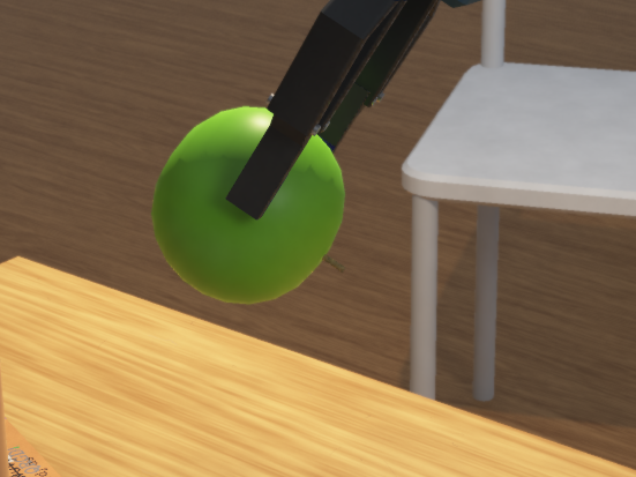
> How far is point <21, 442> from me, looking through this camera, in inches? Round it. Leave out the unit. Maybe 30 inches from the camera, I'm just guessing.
36
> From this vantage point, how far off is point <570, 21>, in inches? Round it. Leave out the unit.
163
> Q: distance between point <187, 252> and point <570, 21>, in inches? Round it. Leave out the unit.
137
